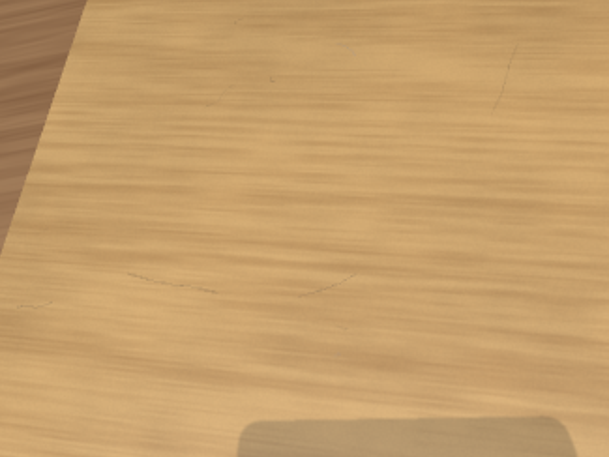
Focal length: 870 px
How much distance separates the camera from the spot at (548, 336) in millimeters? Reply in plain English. The distance between the lens and the spot at (548, 336) is 221 mm.
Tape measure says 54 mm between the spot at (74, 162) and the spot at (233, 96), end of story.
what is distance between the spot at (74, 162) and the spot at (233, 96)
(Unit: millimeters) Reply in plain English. The Euclidean distance from the spot at (74, 162) to the spot at (233, 96) measures 54 mm.
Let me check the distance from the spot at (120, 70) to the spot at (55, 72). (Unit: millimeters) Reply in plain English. The spot at (120, 70) and the spot at (55, 72) are 24 mm apart.
